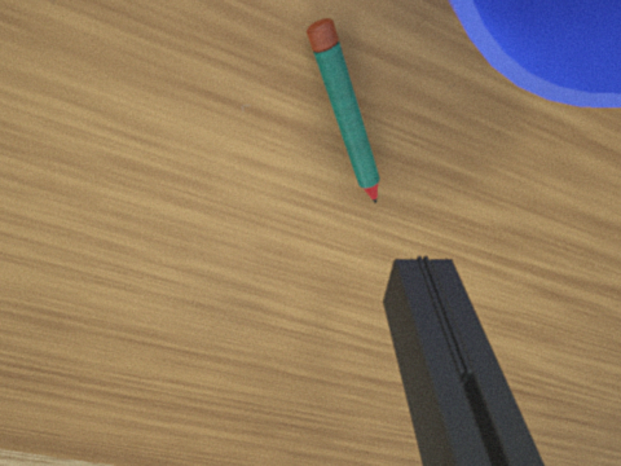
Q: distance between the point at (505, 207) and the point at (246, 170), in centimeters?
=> Approximately 14.1 cm
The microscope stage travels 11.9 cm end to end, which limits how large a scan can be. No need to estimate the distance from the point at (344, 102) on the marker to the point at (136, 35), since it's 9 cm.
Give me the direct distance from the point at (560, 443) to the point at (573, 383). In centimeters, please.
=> Approximately 11.8 cm
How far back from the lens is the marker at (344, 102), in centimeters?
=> Approximately 17.6 cm
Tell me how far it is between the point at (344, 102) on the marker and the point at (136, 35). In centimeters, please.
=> 9 cm
